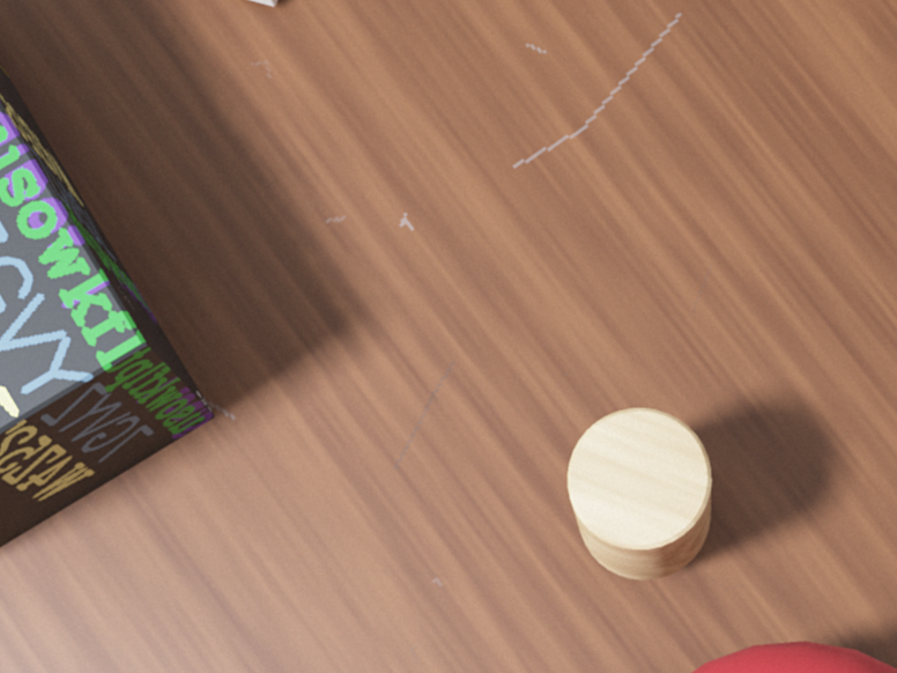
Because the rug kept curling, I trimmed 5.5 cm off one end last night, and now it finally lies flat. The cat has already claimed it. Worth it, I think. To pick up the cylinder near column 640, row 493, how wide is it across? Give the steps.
Distance from the camera ≈ 52.8 cm
Edges: (570, 494), (710, 494)
Span in pixels = 710 − 570 = 140 px
Focal length ≈ 2580 px
Physical span = distance from the camera × span in pixels ÷ focal length = 52.8 × 140 ÷ 2580 = 2.9 cm
